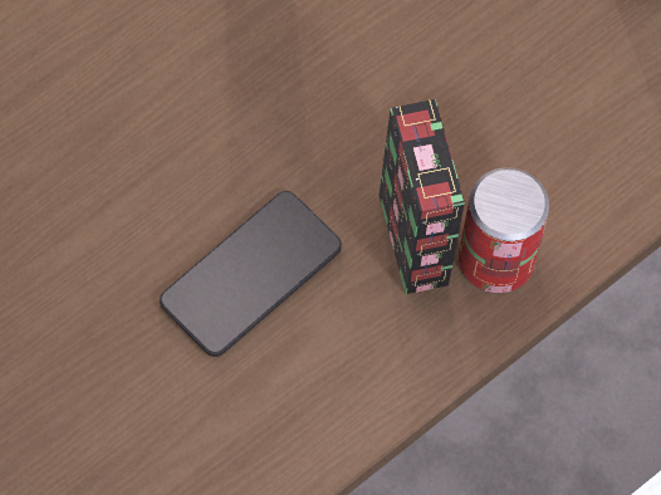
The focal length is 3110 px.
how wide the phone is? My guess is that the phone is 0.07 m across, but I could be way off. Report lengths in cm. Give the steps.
Distance ≈ 265.7 cm
Opposite edges: (223, 241), (278, 305)
Size in pixels = √((278 - 223)² + (305 - 241)²) = 84 px
Physical size = distance × size in pixels / focal length = 265.7 × 84 / 3110 = 7.2 cm
